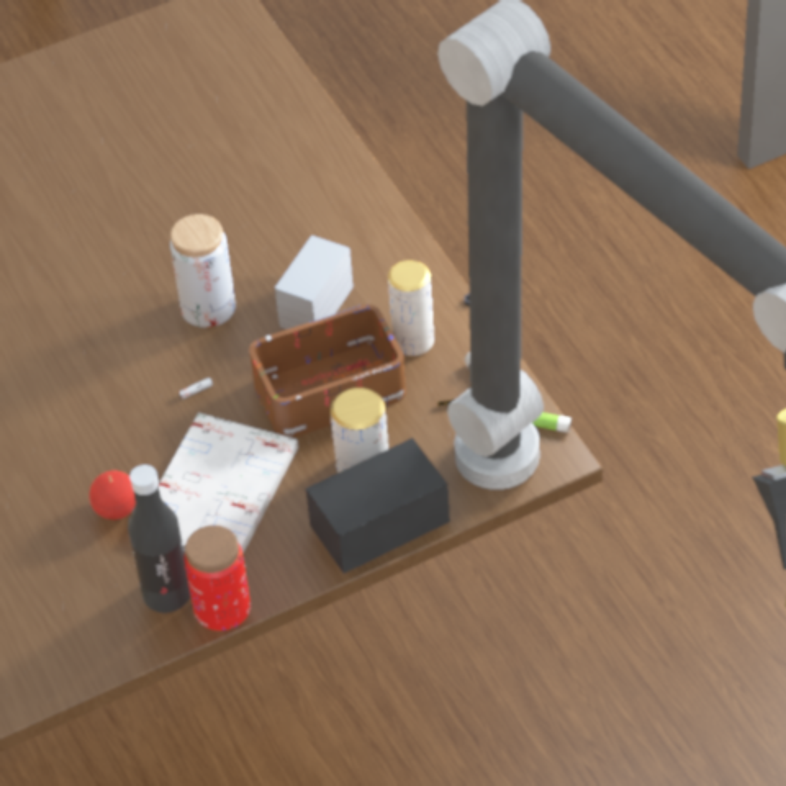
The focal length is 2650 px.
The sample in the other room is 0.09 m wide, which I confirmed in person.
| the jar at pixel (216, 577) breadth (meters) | 0.07 |
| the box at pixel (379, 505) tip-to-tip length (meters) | 0.17 |
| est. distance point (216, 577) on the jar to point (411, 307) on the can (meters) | 0.48 |
